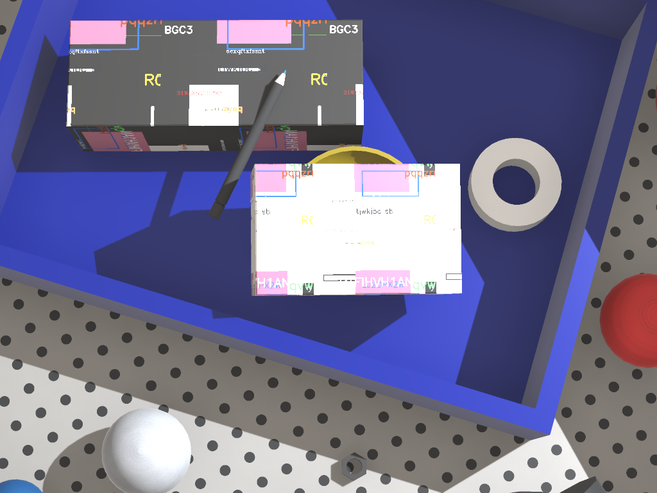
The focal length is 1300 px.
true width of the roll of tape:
6.1 centimeters.
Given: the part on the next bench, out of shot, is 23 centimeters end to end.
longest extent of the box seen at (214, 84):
19 centimeters.
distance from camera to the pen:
83.7 centimeters.
